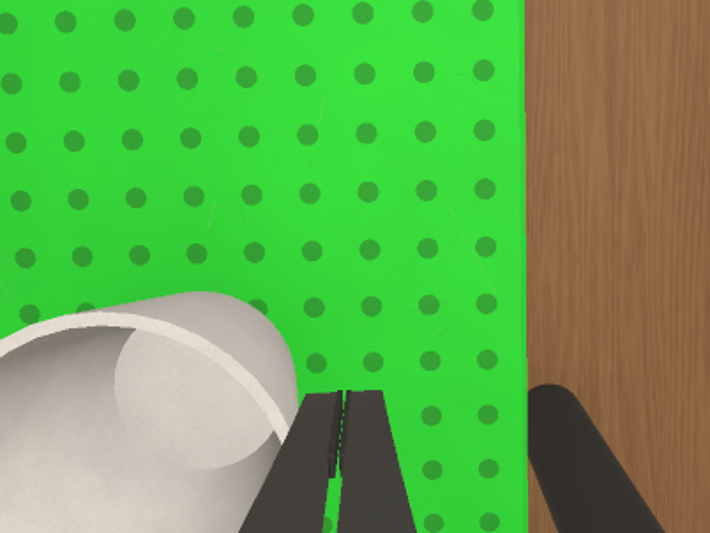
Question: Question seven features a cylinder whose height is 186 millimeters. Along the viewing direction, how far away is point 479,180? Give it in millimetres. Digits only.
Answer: 233

